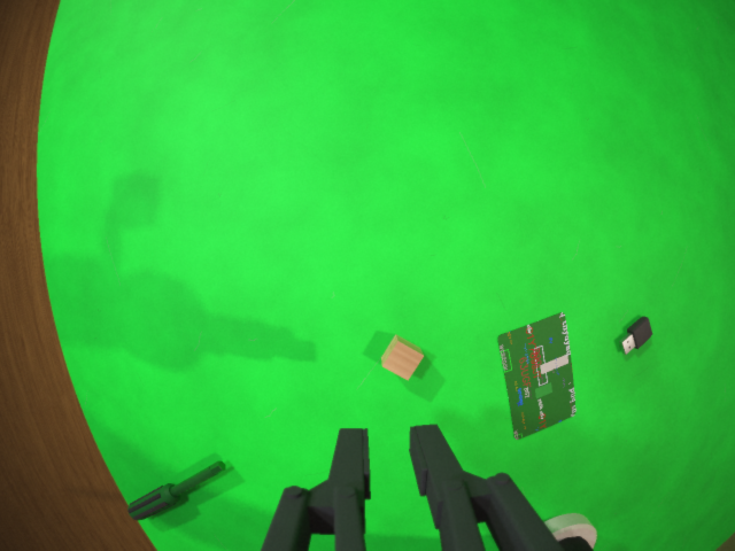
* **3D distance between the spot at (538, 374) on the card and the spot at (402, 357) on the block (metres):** 0.1
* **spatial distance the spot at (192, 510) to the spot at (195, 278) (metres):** 0.21
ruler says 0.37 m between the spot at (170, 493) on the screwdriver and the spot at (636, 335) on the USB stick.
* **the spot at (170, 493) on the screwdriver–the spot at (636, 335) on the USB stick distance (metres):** 0.37
